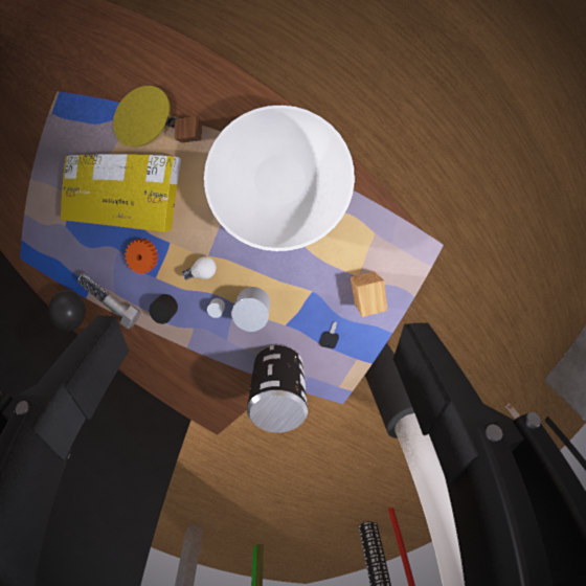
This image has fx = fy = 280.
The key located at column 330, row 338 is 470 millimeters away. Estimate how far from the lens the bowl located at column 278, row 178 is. About 376 millimeters
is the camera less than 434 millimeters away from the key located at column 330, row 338 No
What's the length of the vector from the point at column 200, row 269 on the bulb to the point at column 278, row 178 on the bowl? About 176 millimeters
